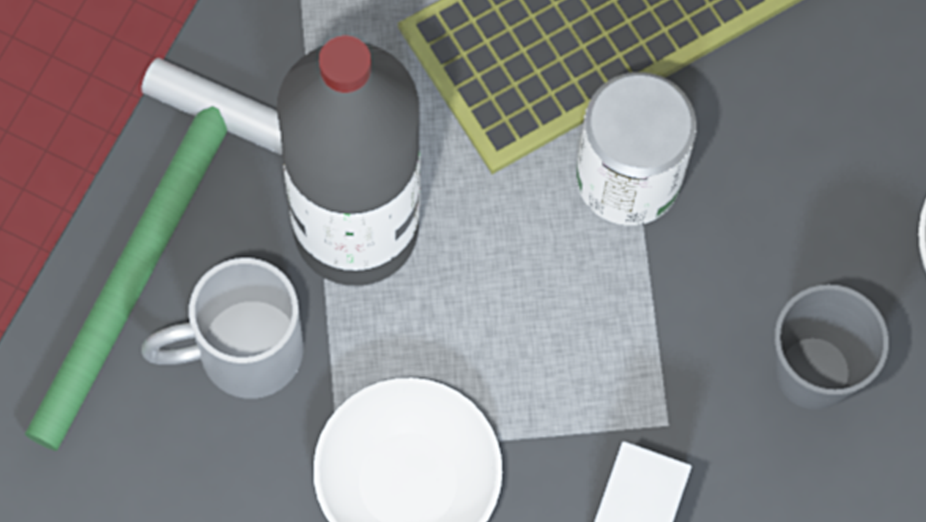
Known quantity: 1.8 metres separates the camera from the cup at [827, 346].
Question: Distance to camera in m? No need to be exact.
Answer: 1.8

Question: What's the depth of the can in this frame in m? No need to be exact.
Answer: 1.7

